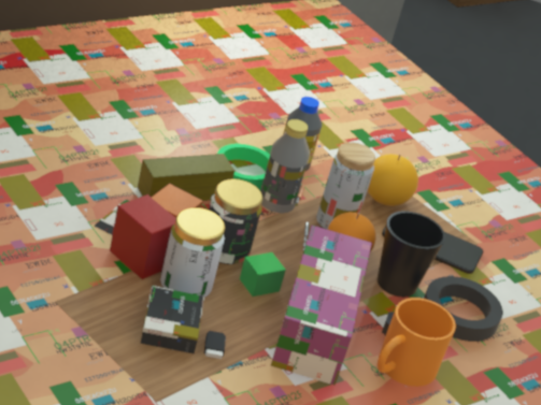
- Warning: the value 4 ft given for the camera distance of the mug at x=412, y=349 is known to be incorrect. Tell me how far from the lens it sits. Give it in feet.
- 5 ft
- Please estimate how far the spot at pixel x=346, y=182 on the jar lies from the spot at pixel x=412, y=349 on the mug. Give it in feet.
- 1 ft
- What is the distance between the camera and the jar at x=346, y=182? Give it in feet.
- 6 ft
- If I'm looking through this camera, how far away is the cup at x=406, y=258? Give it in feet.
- 6 ft
